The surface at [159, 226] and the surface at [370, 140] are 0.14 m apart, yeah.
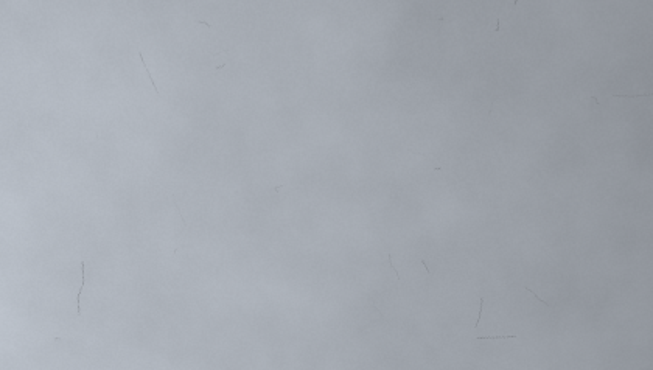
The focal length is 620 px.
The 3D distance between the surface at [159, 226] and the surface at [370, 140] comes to 0.14 m.
